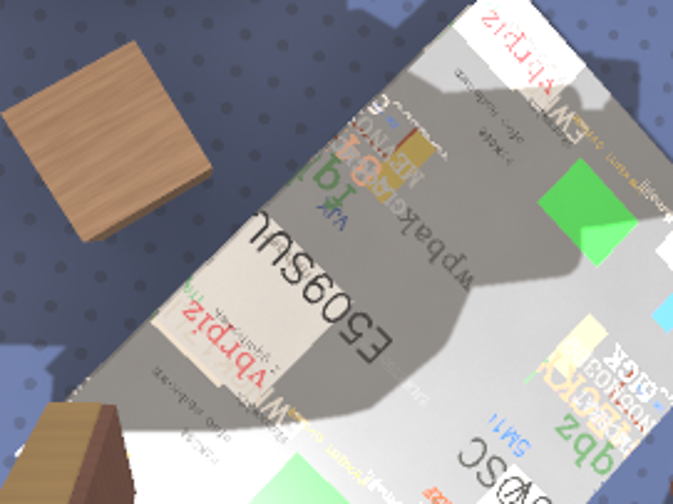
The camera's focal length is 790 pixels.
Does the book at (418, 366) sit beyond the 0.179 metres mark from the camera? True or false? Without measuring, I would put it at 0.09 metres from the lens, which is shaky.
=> true
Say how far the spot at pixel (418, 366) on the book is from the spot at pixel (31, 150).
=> They're about 0.12 metres apart.
